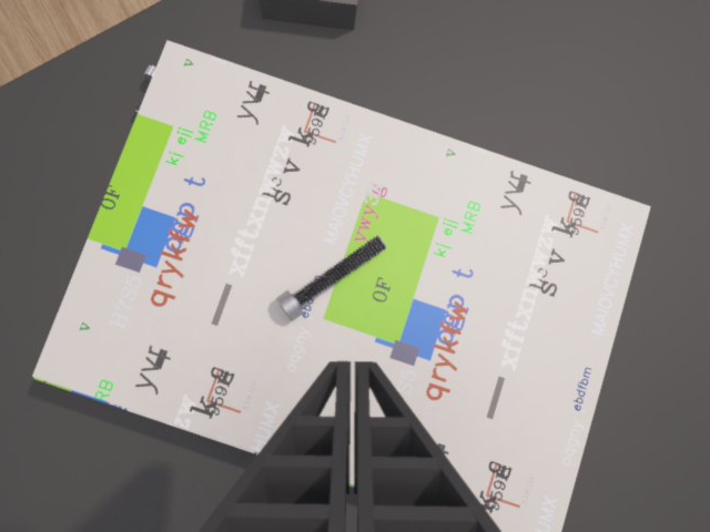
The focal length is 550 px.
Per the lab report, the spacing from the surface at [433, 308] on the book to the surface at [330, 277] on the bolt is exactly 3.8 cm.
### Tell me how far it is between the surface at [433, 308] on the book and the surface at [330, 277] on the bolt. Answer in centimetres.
3.8

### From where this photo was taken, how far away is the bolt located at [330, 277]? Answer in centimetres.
18.5

